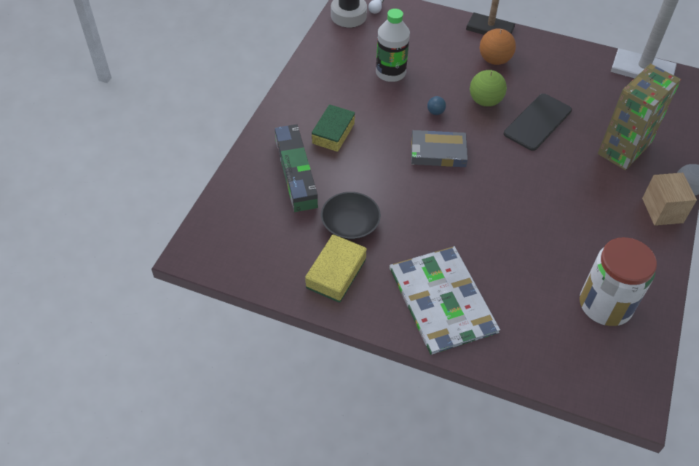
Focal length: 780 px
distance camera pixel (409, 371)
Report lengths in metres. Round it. 2.2
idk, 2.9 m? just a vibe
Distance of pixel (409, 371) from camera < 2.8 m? yep
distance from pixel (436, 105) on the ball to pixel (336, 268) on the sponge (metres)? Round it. 0.4
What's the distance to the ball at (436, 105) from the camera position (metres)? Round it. 1.5
